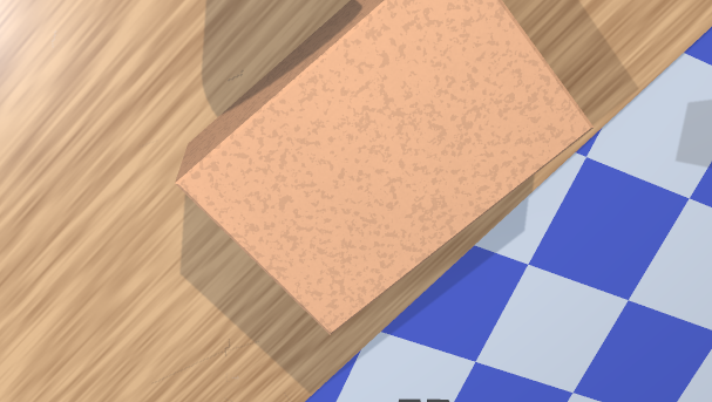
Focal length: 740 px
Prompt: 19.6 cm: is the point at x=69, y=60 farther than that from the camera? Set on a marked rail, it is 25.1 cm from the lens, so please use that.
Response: yep

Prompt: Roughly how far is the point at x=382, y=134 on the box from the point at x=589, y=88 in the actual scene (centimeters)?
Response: 9.6 cm

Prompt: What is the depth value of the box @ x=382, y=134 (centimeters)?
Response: 22.6 cm

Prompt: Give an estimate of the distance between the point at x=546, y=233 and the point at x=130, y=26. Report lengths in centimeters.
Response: 17.7 cm

